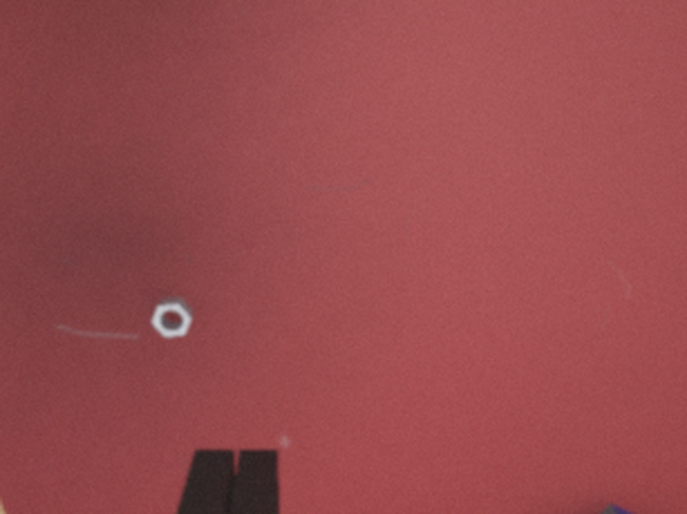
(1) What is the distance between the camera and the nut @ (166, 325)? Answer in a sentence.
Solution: It's about 0.19 metres away.
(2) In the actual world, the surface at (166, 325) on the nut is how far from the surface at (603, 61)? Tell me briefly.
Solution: Estimated: 0.134 metres.
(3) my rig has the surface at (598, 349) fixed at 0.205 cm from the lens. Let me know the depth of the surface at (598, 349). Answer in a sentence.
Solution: About 0.205 metres, going by the photo. Is 0.205 cm a typo?
